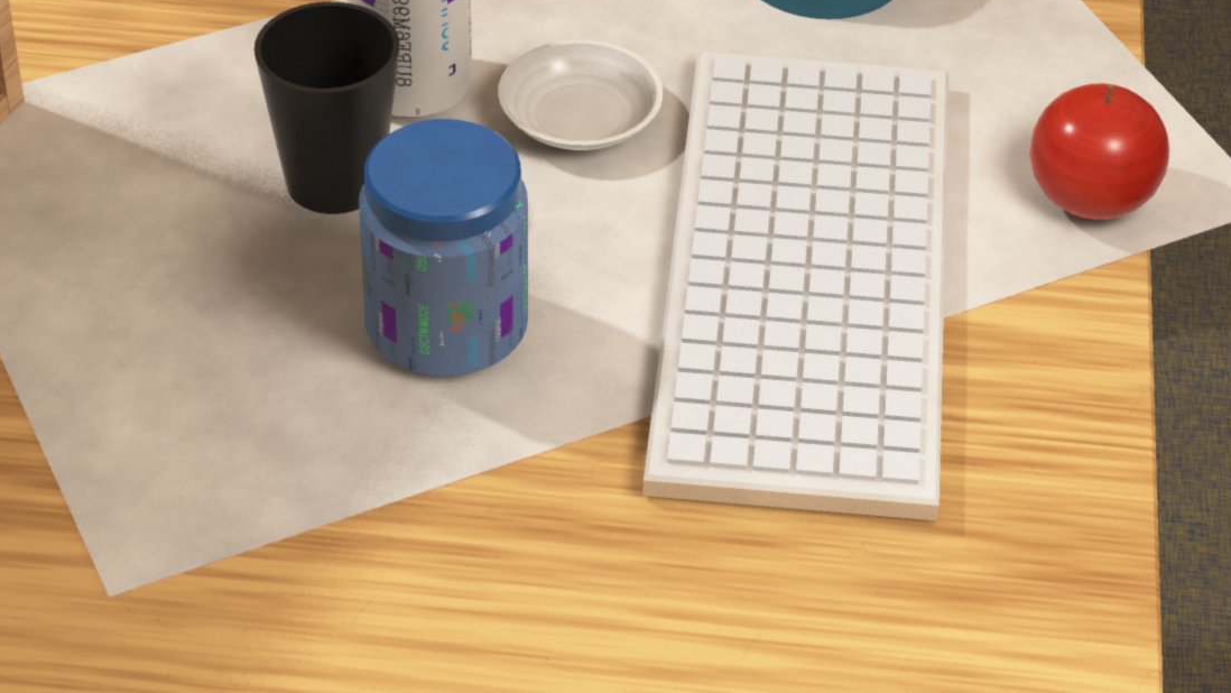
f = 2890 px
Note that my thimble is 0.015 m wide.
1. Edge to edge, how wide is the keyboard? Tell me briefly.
For the keyboard, the width is 0.13 m.
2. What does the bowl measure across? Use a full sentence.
The span of the bowl from edge to edge is 0.08 m.
